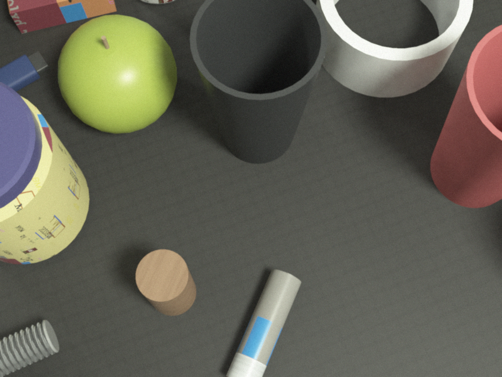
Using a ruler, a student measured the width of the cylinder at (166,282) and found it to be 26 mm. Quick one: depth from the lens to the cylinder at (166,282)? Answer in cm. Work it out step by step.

Physical size = 2.6 cm (from the question)
Edges: (147, 299), (186, 265)
Apparent size = √((186 - 147)² + (299 - 265)²) = 52 px
Focal length ≈ 690 px
Depth = focal length · physical size / apparent size = 690 · 2.6 / 52 = 34.5 cm
